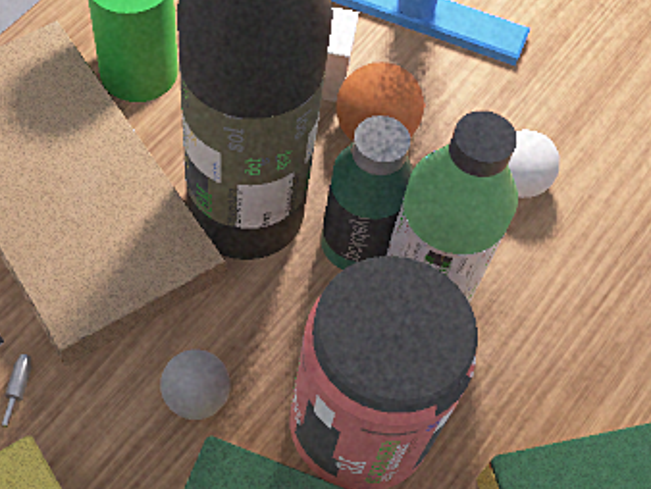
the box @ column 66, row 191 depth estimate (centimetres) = 62.5
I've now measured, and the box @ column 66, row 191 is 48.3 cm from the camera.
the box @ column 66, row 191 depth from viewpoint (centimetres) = 48.3
